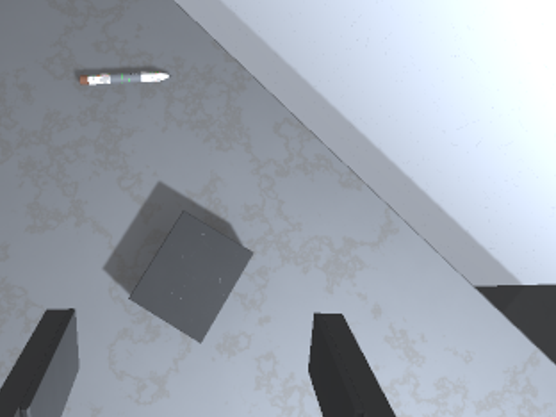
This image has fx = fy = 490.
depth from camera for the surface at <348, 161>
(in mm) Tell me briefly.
Relative to the camera, the surface at <348, 161> sits at a depth of 1145 millimetres.
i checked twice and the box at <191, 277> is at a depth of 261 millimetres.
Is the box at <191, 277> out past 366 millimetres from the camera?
no
